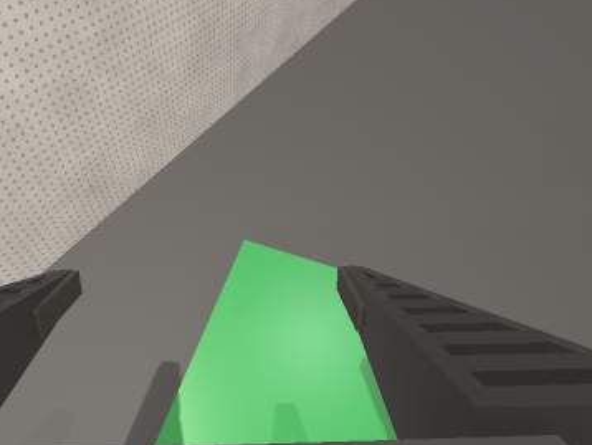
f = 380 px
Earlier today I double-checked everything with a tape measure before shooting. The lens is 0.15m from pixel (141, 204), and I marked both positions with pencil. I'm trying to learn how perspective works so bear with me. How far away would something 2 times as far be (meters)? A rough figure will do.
0.3m
